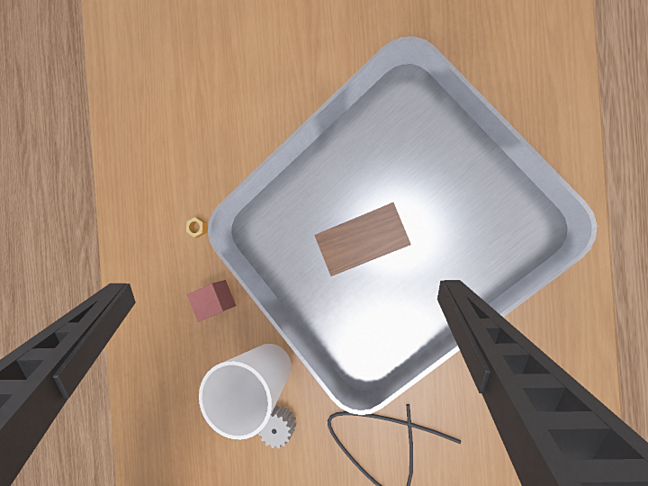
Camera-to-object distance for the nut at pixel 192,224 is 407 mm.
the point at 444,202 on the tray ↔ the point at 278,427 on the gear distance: 278 mm
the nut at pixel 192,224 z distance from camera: 407 mm
